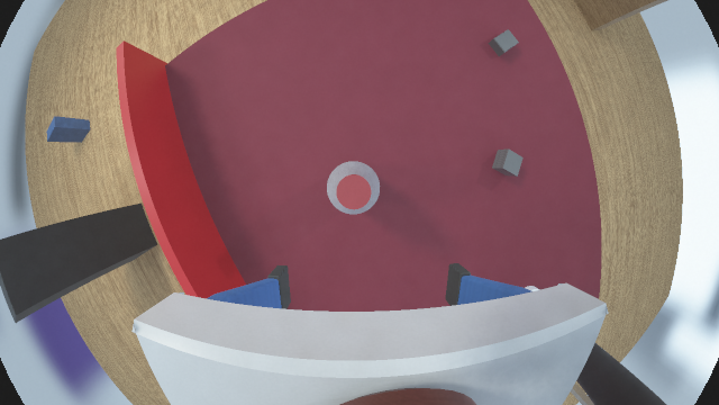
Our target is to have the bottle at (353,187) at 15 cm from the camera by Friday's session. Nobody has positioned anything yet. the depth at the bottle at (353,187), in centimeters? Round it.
about 21 cm
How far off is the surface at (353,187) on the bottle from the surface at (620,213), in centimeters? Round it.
about 252 cm
